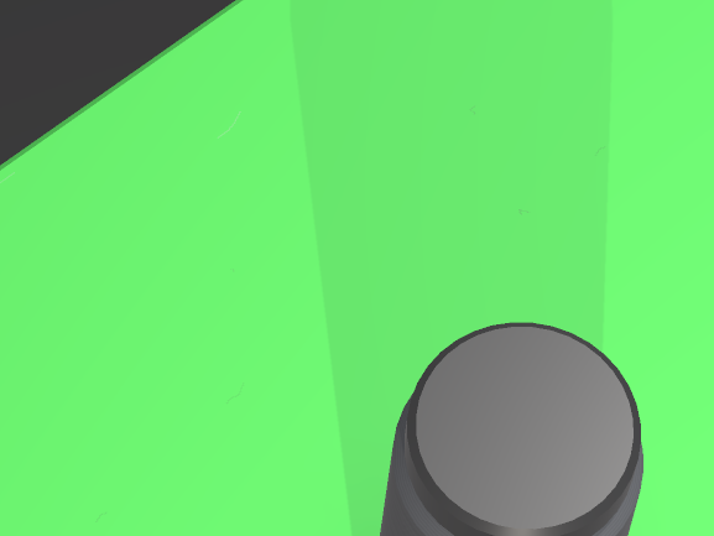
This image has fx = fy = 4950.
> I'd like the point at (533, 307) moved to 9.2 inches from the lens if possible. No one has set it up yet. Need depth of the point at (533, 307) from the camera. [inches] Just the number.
52.7
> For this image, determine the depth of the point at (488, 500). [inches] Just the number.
45.4
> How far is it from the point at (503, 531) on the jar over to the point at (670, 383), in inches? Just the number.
7.5
